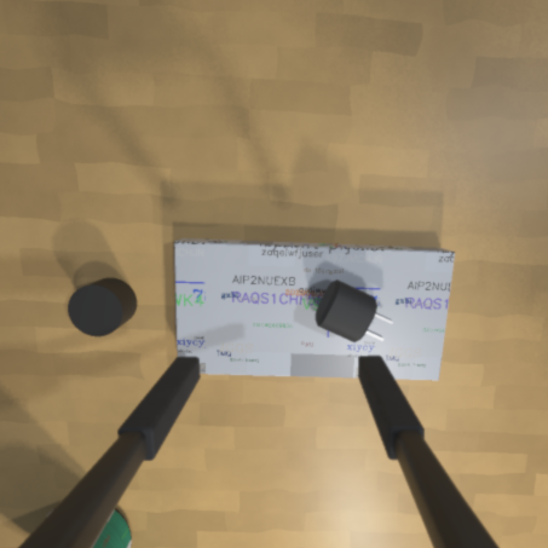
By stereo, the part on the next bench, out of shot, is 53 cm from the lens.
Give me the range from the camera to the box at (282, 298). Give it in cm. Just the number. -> 21.7
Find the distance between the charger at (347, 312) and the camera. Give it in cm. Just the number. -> 19.1
